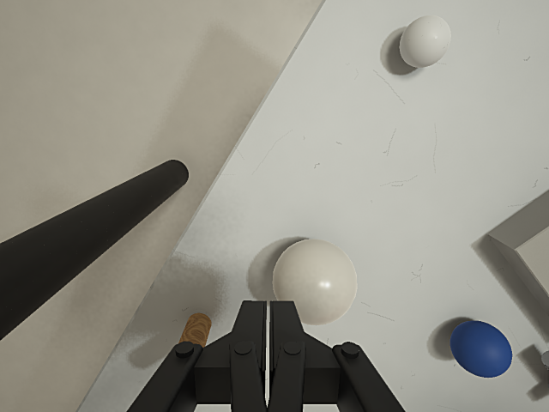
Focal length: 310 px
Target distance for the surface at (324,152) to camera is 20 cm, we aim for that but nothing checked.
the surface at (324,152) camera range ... 21.2 cm
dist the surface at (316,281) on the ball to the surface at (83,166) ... 102.1 cm
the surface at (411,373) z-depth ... 27 cm
